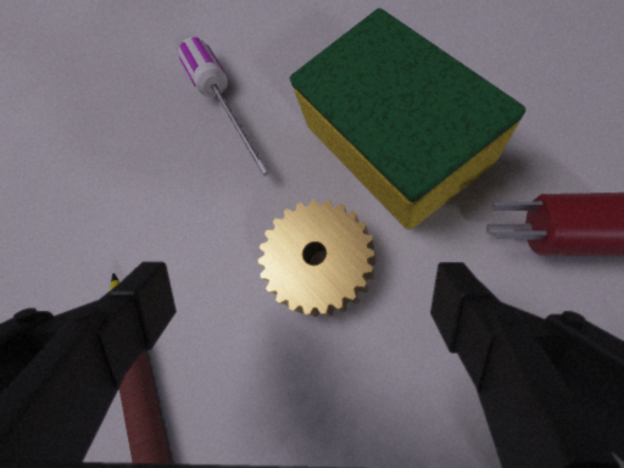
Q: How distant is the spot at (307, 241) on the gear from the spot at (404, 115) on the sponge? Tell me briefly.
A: approx 7 centimetres
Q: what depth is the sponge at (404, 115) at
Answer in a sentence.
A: It's roughly 13.6 centimetres from the lens.
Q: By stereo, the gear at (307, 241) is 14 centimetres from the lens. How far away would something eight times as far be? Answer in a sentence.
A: Going by the figure you gave, it's 112 centimetres.
